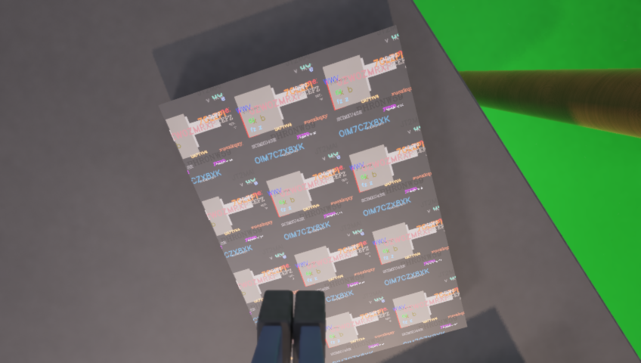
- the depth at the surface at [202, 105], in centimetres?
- Roughly 24 centimeters.
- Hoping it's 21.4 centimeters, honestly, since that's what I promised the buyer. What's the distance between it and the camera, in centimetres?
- Close to 24 centimeters.
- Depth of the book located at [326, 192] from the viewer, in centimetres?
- Depth: 25.9 centimeters.
